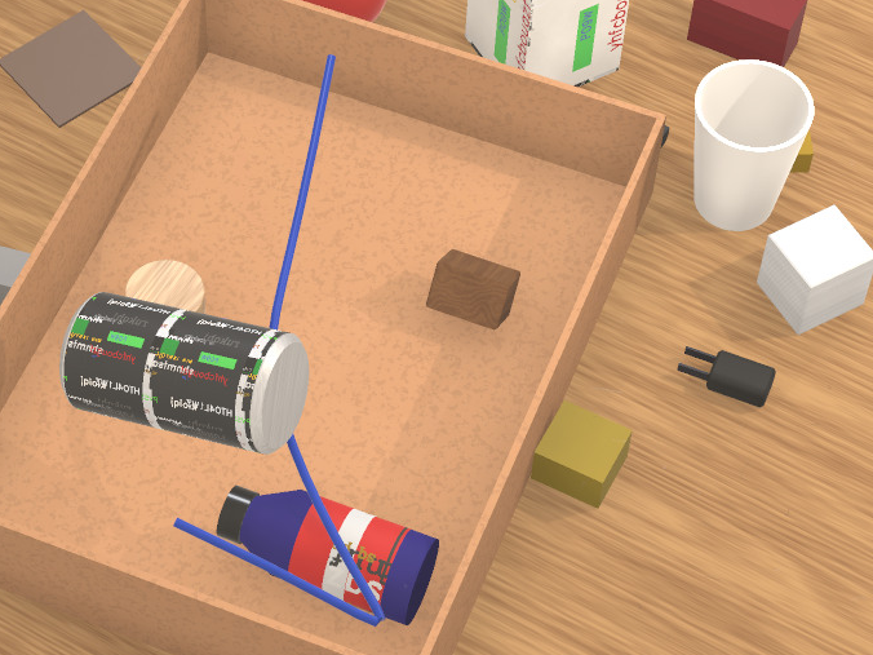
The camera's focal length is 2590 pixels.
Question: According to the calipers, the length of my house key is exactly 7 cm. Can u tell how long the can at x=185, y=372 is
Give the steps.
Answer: Distance from the camera ≈ 139.3 cm
Edge pixels: (64, 342), (305, 400)
Size in pixels = √((305 − 64)² + (400 − 342)²) = 248 px
Actual size = distance from the camera × size in pixels / focal length = 139.3 × 248 / 2590 = 13.3 cm
